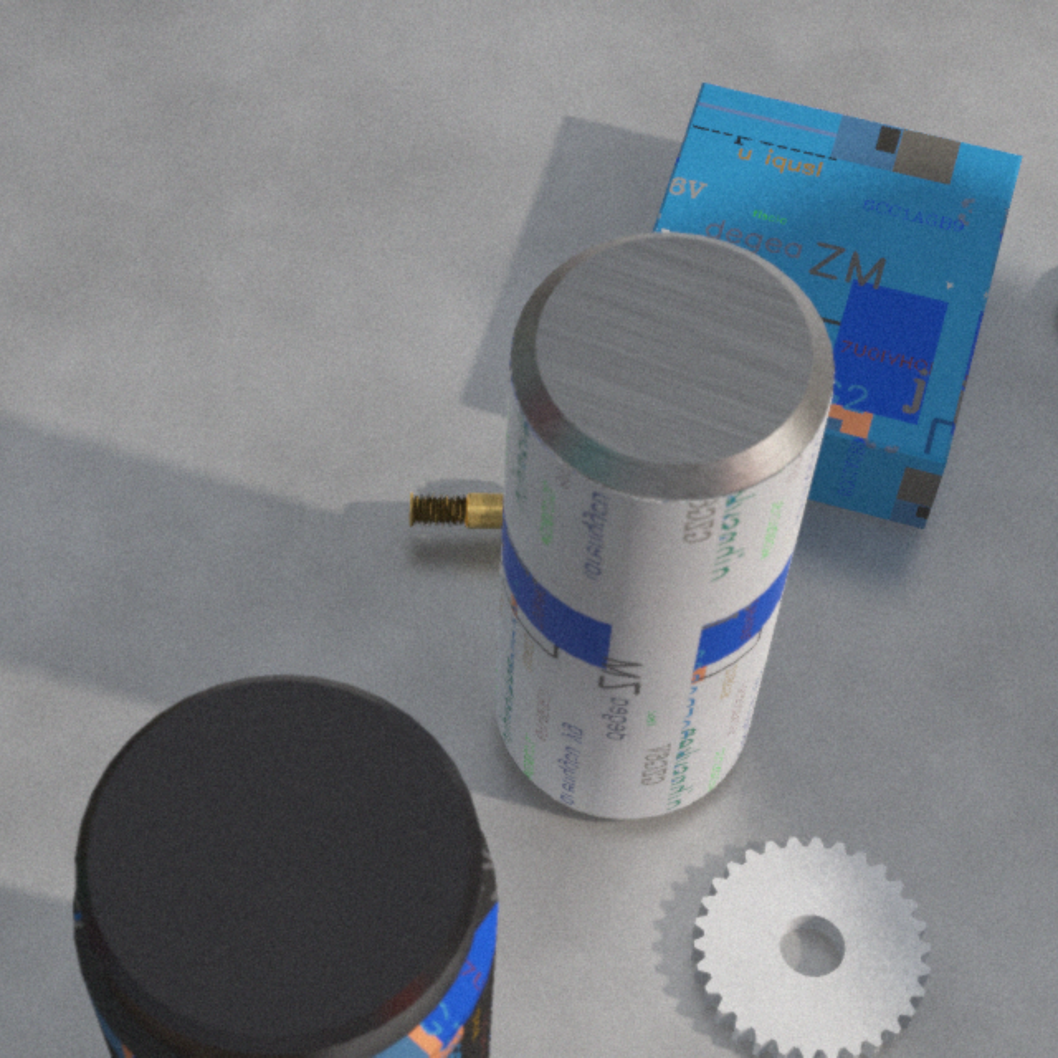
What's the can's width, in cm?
Somewhere near 5.1 cm.
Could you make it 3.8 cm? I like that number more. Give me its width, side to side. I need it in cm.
I'd estimate 5.1 cm.
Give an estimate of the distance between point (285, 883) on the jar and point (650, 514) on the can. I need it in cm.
approx 8.9 cm
